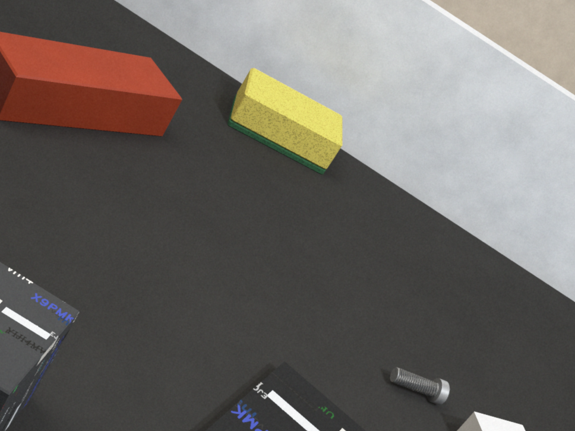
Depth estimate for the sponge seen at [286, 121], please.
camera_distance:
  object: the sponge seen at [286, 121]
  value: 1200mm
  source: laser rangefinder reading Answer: 1200mm
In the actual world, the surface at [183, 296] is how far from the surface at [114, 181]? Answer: Approximately 165mm
